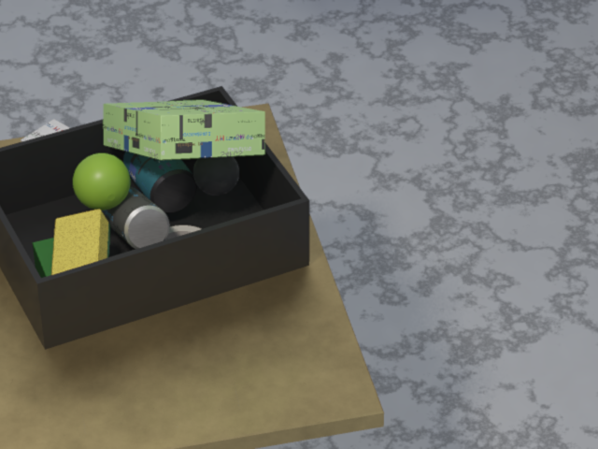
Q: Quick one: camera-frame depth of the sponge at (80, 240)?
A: 2.62 m
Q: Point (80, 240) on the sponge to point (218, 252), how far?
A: 0.19 m
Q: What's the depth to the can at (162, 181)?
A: 2.73 m
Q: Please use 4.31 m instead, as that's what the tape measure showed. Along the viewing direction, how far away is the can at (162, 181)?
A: 4.31 m
